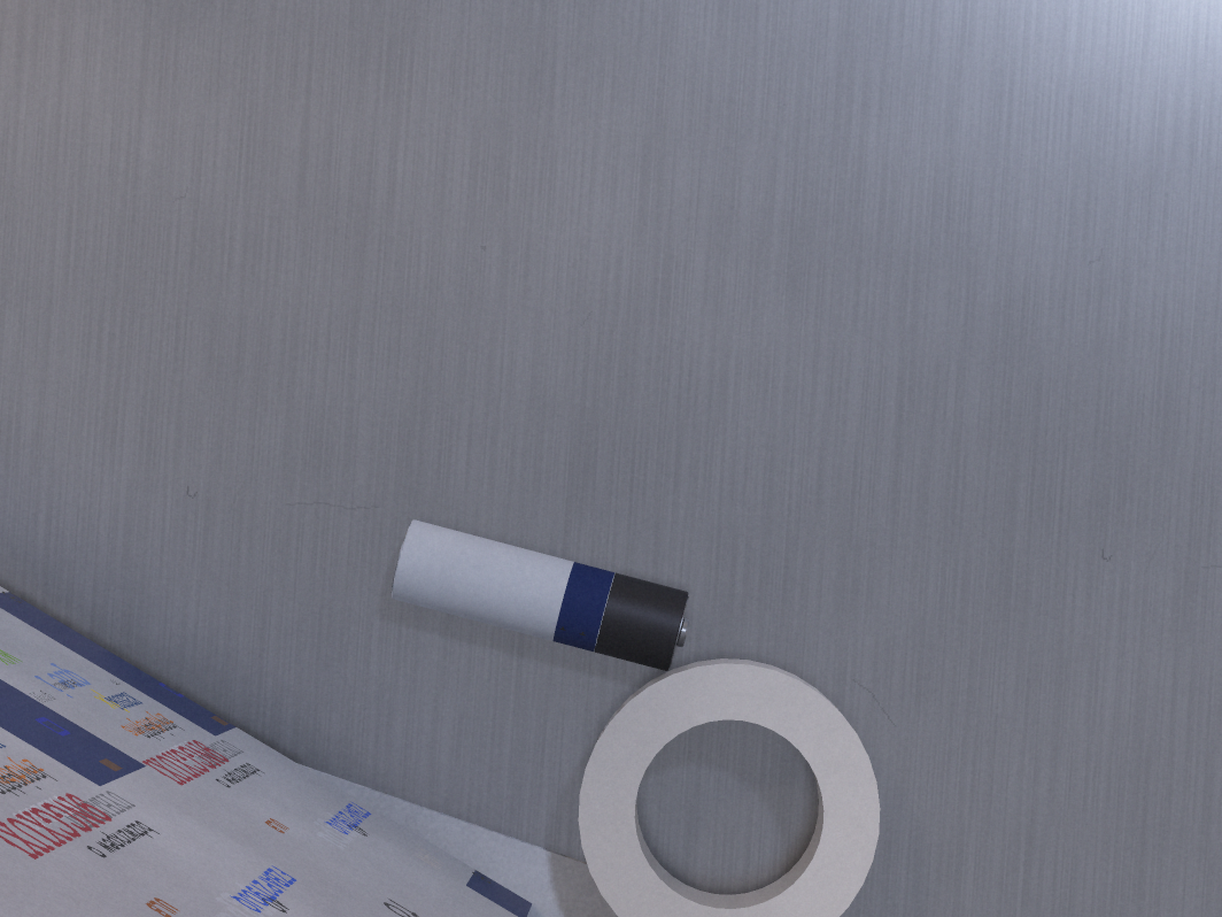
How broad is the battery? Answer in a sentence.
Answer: In reality, the battery is 14mm wide.
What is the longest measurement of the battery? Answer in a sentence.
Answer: The true length of the battery, not its pixel size, is 51mm.
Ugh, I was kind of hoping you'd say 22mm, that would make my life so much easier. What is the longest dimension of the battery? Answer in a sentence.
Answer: The overall length of the battery works out to 51mm.
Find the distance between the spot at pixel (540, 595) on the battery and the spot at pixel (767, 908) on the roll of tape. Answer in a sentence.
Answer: Going straight from the spot at pixel (540, 595) on the battery to the spot at pixel (767, 908) on the roll of tape covers 66mm.
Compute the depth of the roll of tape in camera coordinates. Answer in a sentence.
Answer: The depth of the roll of tape is 489mm.
